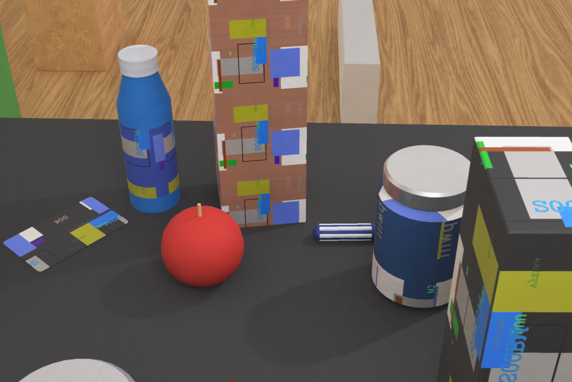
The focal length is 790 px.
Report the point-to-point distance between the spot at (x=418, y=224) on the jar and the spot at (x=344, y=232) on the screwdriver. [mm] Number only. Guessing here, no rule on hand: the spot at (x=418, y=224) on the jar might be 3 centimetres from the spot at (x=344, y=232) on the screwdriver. 113
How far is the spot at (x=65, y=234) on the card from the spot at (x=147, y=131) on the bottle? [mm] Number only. 109
